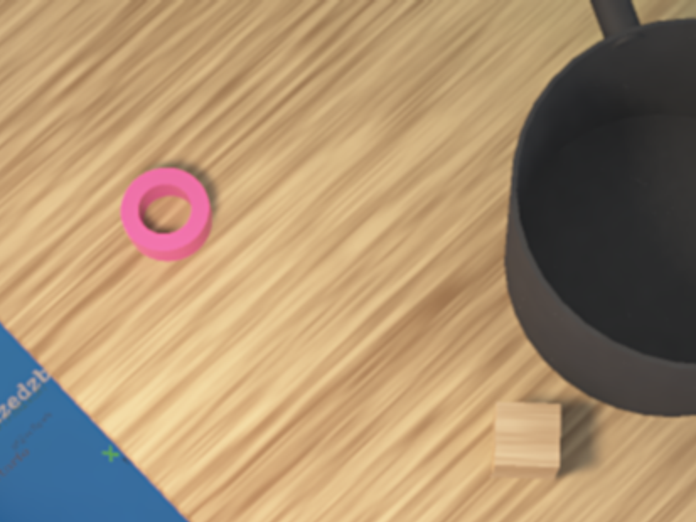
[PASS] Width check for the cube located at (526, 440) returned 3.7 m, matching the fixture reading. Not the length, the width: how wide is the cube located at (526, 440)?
Roughly 3.7 cm. The 3.7 m figure must have the wrong number or unit.
